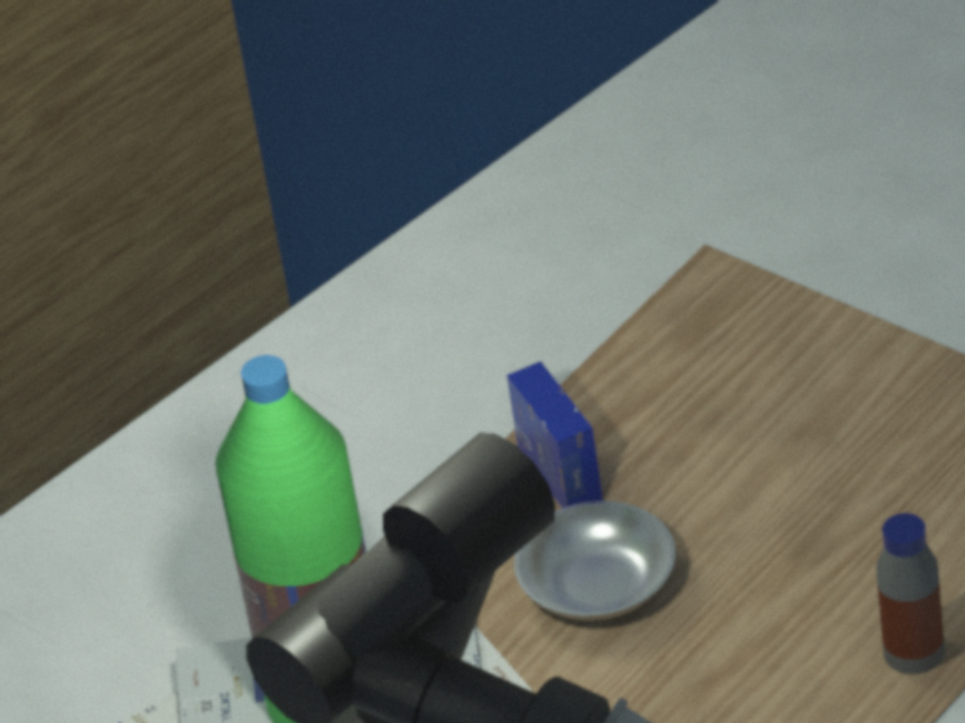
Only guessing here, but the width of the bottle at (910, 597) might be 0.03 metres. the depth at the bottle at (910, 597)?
3.53 metres
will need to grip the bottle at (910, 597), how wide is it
0.04 metres
